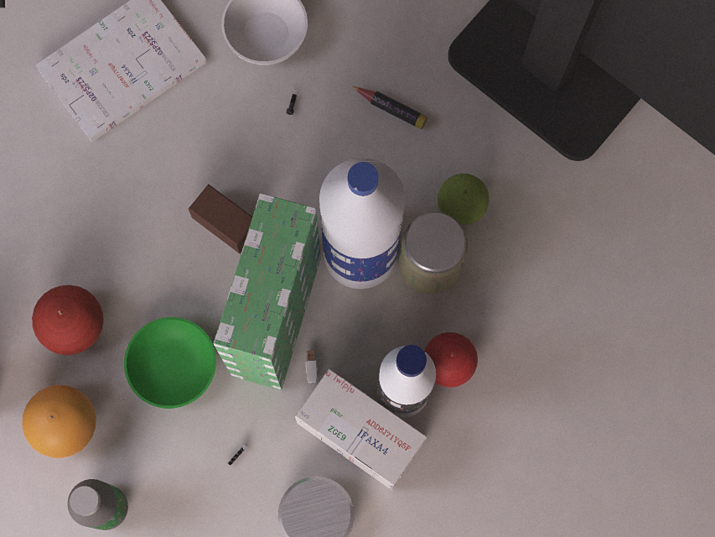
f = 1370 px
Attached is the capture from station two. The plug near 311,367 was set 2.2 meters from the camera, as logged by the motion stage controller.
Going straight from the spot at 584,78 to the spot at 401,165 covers 0.3 meters.
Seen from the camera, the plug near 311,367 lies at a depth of 2.2 meters.
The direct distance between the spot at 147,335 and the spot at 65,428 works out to 0.2 meters.
